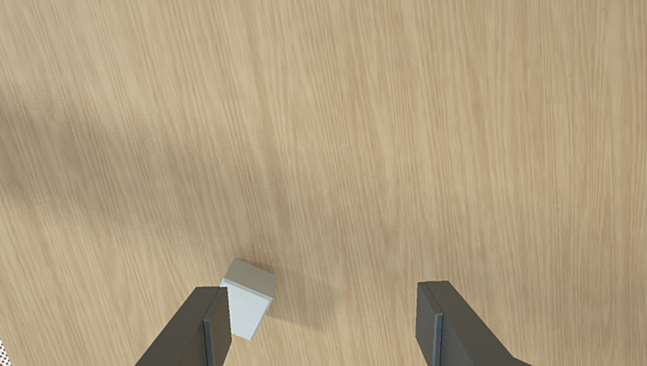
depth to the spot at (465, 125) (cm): 20
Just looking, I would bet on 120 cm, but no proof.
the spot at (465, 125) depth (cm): 20
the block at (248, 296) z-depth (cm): 19
